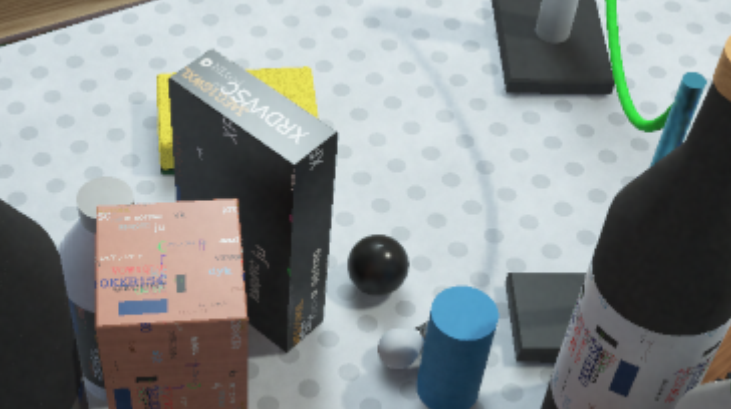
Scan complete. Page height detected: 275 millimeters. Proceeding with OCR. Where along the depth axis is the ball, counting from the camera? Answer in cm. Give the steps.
Physical span ≈ 3.8 cm
Edges: (348, 265), (408, 265)
Span in the image = 408 − 348 = 60 px
Focal length ≈ 1280 px
Distance from the camera = focal length × physical span / span in the image = 1280 × 3.8 / 60 = 81.1 cm
